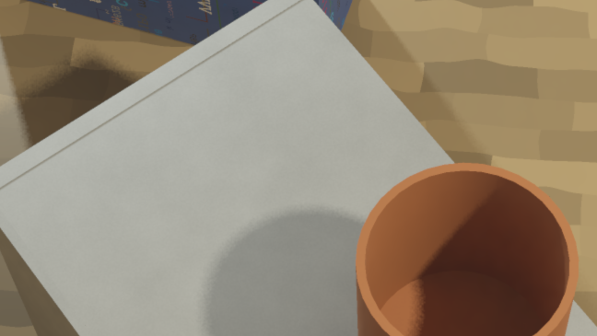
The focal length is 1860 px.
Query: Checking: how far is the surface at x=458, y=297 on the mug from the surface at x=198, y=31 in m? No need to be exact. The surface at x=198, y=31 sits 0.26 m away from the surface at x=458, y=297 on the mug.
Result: 0.26 m
